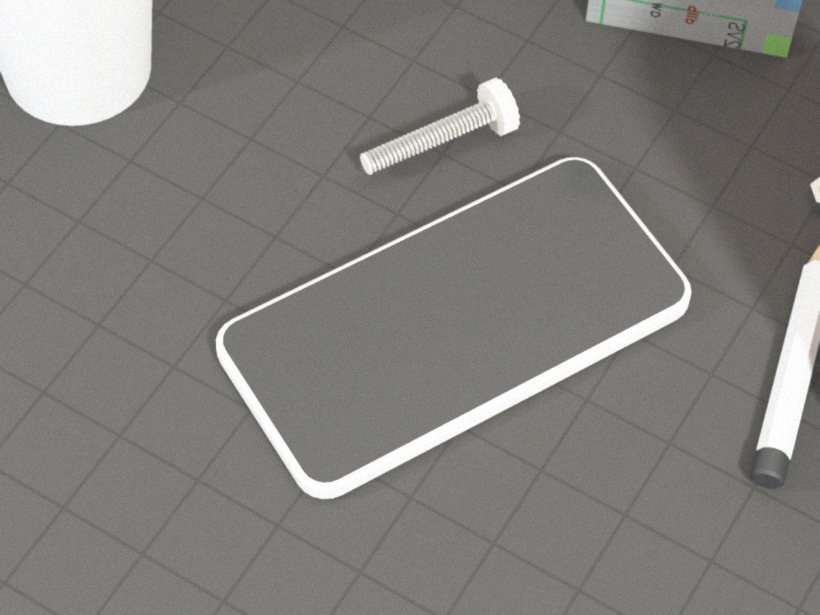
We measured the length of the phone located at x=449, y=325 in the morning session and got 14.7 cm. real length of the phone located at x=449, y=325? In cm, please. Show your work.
True size = 14.7 cm, as given
So the length is 14.7 cm.
